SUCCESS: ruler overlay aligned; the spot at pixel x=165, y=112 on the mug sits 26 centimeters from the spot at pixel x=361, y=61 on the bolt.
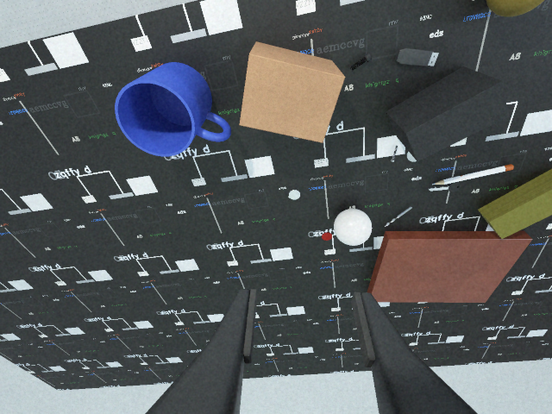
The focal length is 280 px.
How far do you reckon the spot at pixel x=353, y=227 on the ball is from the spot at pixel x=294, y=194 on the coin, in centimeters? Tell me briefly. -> Straight line: 10.6 cm.
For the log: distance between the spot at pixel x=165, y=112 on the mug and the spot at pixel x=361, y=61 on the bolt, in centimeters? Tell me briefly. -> I get 26 cm.
